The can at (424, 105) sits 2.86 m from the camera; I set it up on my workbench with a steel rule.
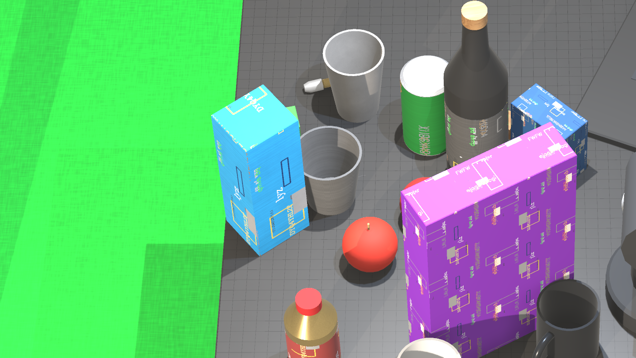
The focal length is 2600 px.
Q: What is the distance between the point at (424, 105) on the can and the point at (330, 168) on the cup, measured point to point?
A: The straight-line distance between the point at (424, 105) on the can and the point at (330, 168) on the cup is 0.13 m.
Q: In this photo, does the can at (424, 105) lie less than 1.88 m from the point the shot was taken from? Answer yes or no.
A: no
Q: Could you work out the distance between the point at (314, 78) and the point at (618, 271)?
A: In the real scene, the point at (314, 78) and the point at (618, 271) are separated by 0.45 m, point to point.
